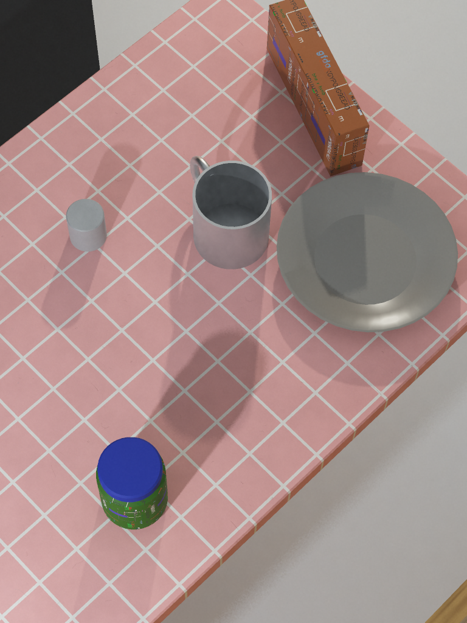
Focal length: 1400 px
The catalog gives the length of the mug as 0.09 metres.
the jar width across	0.05 metres.
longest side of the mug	0.09 metres.
